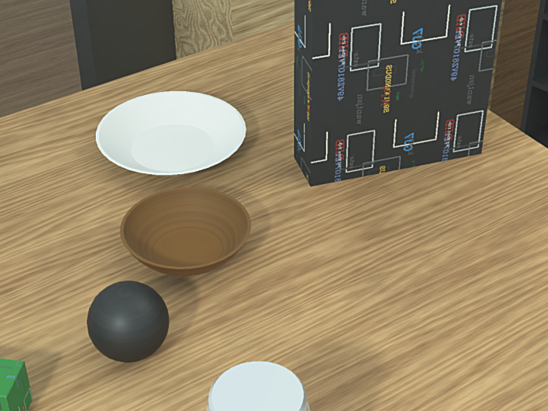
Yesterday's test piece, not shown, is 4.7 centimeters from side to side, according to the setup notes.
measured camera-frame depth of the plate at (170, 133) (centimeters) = 116.2
